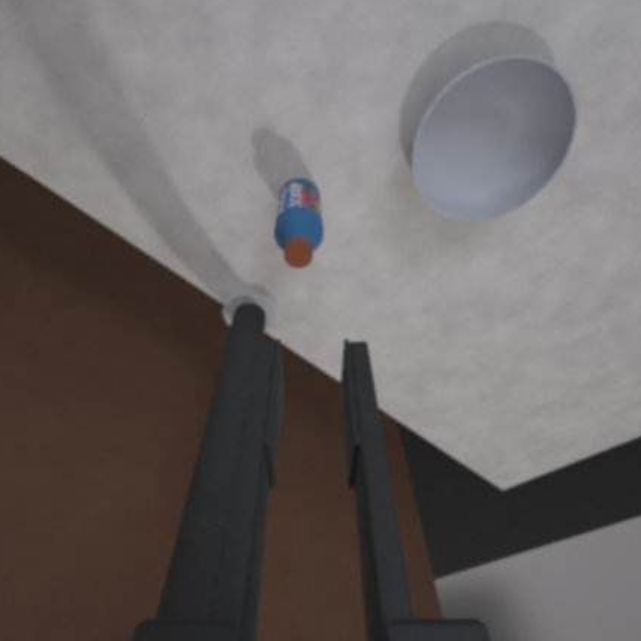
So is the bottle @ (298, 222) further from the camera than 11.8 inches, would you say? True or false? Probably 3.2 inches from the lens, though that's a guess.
True.

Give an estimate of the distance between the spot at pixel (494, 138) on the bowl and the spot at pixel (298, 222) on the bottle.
11 inches.

